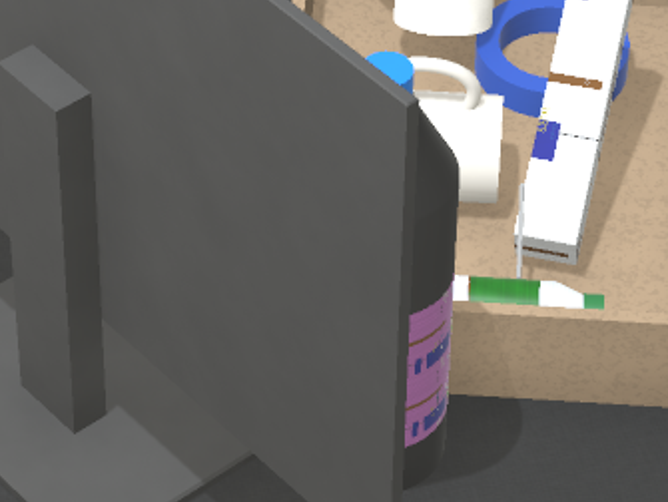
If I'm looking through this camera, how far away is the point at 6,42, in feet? 6.3
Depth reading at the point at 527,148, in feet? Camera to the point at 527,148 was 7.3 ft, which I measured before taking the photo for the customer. 7.3
